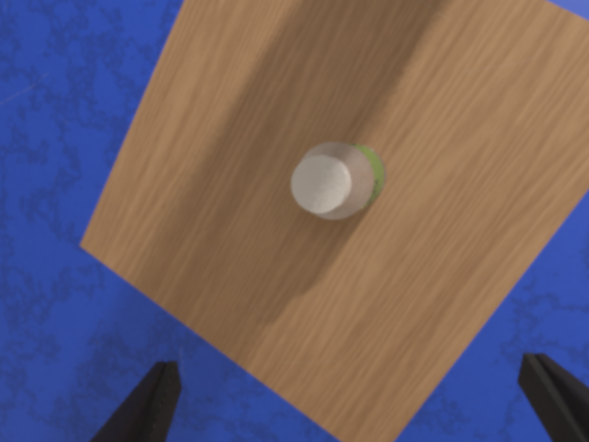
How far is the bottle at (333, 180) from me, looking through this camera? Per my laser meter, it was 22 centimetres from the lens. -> Depth: 22 centimetres.
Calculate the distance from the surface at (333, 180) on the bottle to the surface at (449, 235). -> I get 12.3 centimetres.
